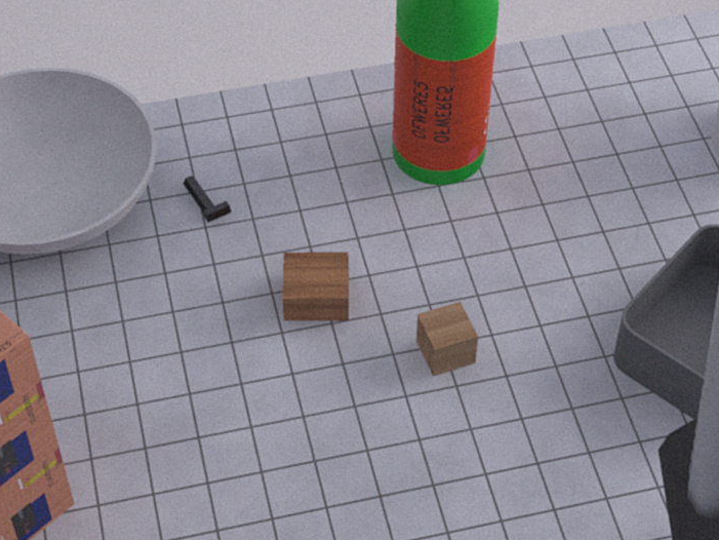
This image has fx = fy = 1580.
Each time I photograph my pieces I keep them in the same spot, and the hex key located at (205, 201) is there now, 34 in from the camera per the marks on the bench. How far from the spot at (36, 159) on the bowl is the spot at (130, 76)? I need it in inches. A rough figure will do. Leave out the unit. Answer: 43
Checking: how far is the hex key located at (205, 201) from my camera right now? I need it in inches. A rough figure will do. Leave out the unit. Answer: 34
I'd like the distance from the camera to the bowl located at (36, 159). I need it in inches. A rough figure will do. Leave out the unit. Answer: 35
